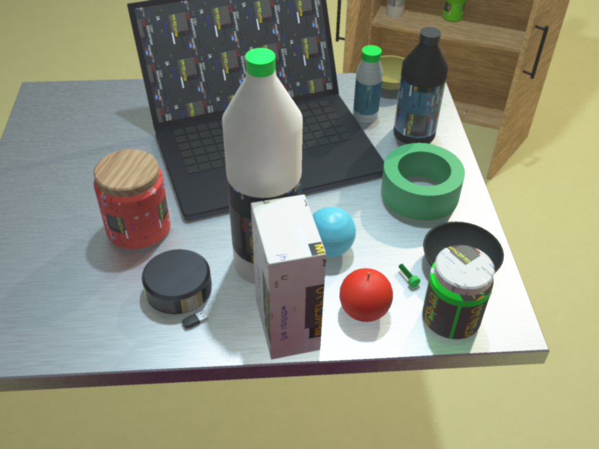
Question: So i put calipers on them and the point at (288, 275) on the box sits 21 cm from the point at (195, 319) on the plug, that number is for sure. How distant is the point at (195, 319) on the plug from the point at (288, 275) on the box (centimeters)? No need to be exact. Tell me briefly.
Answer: No need to estimate: it's 21 cm.

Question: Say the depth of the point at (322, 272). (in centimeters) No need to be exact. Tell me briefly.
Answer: The camera is 82 cm from the point at (322, 272).

